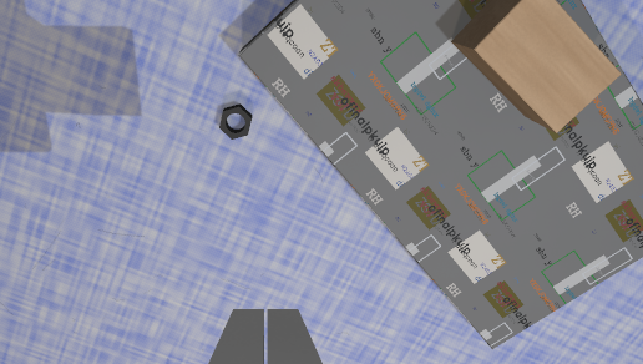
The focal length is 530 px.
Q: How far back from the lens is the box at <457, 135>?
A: 27.5 centimetres
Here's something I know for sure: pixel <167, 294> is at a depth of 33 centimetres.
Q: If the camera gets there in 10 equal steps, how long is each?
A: 3.3 centimetres
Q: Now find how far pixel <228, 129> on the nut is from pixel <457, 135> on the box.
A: 12 centimetres
